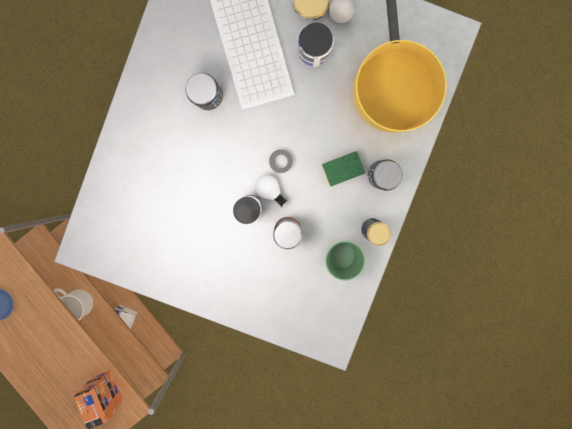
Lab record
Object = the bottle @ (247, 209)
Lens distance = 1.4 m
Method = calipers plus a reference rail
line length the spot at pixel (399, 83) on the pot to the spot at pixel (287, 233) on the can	0.4 m
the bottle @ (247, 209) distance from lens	1.4 m
